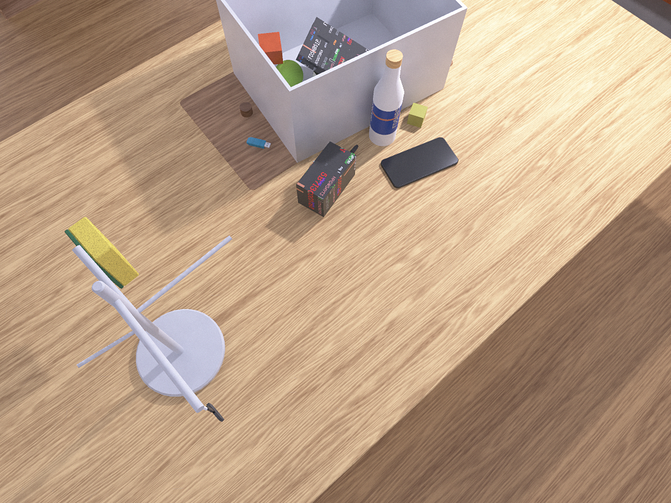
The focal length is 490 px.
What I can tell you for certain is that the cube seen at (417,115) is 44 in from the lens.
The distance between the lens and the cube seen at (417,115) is 44 in.
